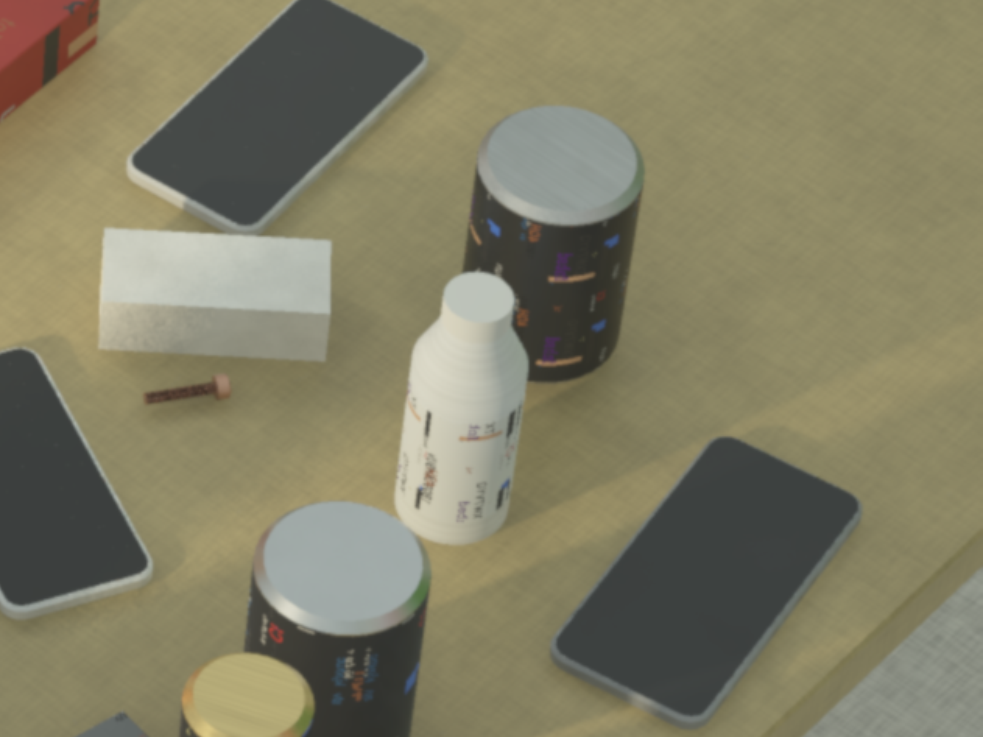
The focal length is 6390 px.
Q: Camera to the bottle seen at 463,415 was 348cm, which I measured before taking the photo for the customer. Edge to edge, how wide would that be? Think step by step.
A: Distance from the camera ≈ 348.0 cm (as stated)
Endpoints: (407, 400), (521, 416)
Span in pixels = √((521 - 407)² + (416 - 400)²) = 115 px
Real span = distance from the camera × span in pixels / focal length = 348.0 × 115 / 6390 = 6.3 cm
